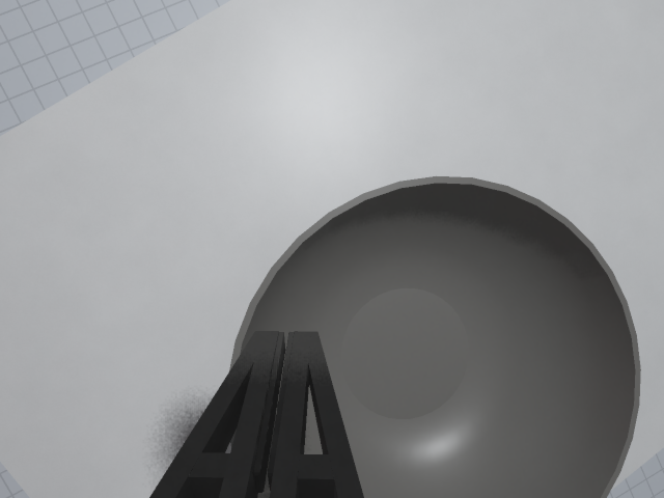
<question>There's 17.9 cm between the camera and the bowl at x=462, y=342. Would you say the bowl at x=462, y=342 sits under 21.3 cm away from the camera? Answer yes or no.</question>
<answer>yes</answer>
